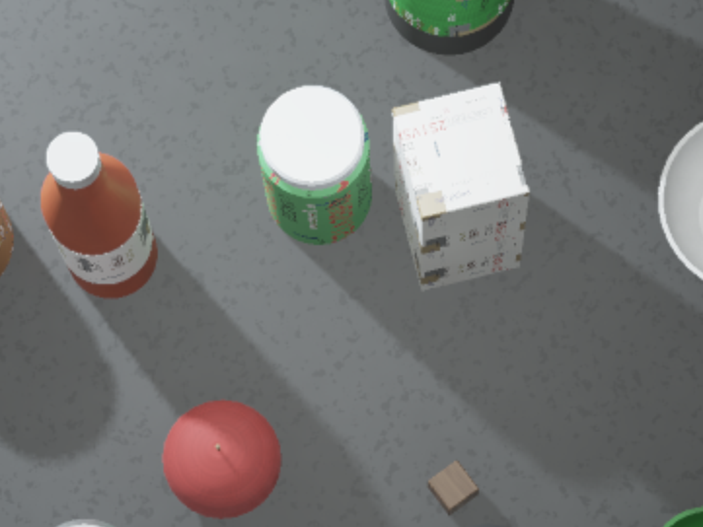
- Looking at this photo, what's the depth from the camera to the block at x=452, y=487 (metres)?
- around 1.9 m
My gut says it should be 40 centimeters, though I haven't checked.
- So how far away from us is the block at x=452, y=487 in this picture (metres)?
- around 1.9 m
